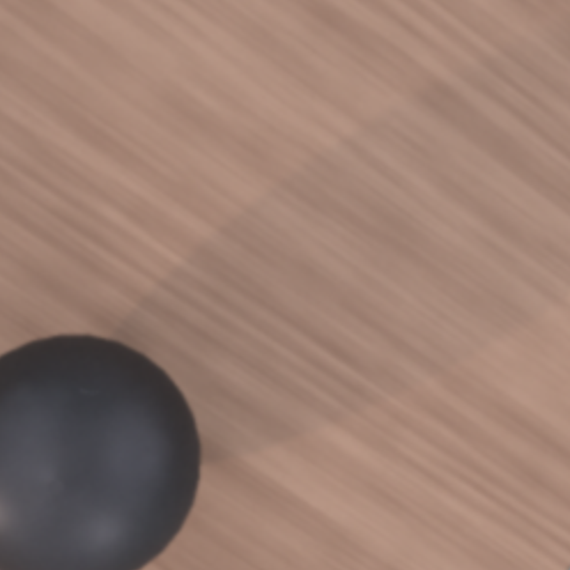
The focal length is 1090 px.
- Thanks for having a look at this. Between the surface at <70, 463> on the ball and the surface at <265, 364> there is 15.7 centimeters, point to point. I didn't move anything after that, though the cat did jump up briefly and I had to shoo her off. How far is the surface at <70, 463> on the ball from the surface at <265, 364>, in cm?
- As the crow flies, the surface at <70, 463> on the ball to the surface at <265, 364> is 15.7 centimeters.
